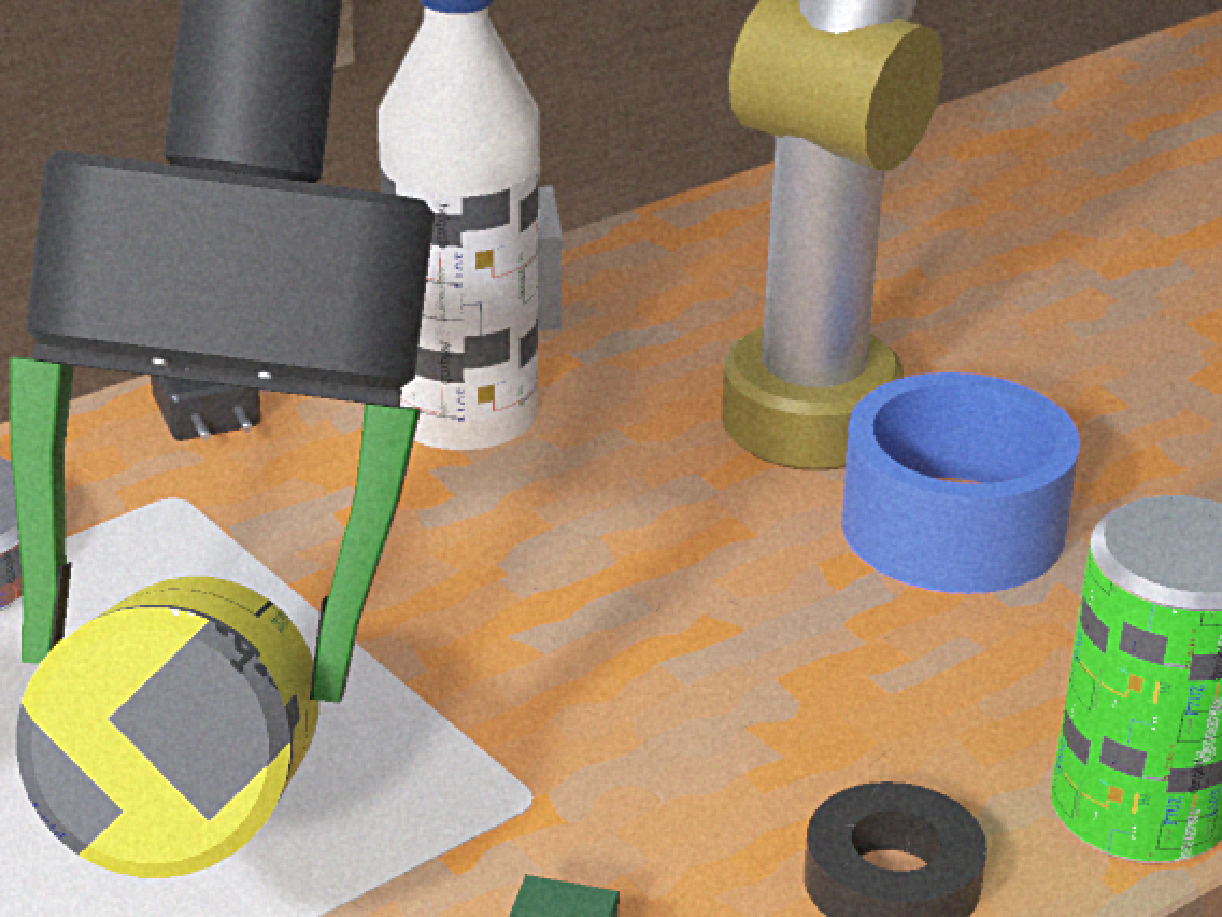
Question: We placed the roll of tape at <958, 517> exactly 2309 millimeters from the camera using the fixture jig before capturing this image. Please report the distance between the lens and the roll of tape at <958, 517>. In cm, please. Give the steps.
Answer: Distance from the camera = 230.9 cm (given)
So the depth is 230.9 cm.
